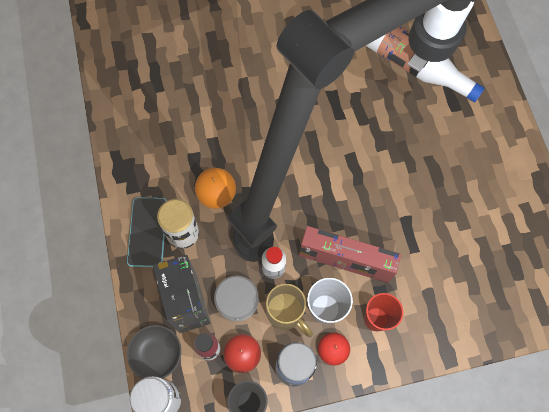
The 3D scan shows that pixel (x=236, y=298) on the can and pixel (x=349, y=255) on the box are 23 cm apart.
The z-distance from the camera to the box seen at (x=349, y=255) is 114.9 cm.
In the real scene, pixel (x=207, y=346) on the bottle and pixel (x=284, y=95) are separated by 49.5 cm, point to point.
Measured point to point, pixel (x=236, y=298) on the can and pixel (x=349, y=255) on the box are 23 cm apart.
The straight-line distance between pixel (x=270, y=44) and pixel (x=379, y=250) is 55.3 cm.
